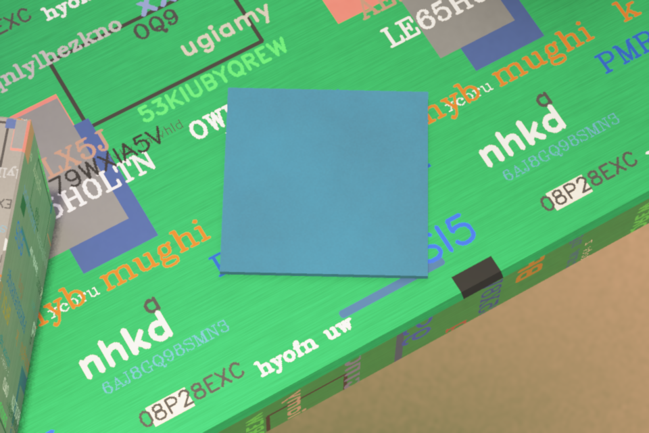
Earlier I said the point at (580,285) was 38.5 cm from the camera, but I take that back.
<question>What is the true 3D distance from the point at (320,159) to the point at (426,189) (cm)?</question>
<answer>3.9 cm</answer>
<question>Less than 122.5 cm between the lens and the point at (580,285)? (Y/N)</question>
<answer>N</answer>
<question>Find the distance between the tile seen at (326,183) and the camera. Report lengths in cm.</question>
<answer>75.7 cm</answer>
